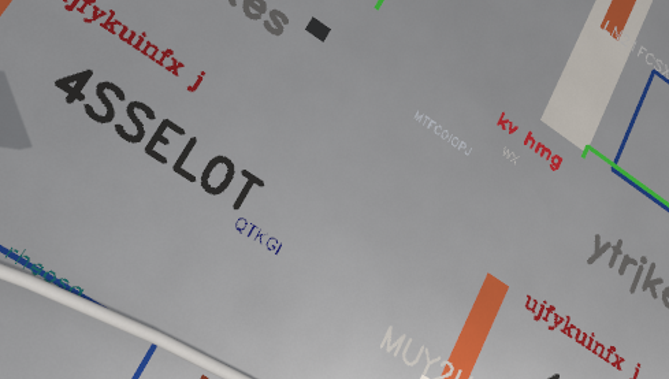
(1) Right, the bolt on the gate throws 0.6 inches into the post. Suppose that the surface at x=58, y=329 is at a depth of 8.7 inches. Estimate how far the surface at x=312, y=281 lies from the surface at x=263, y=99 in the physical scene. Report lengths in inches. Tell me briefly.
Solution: Straight line: 2.6 inches.
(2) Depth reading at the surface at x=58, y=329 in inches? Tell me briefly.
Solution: That's 8.7 inches.
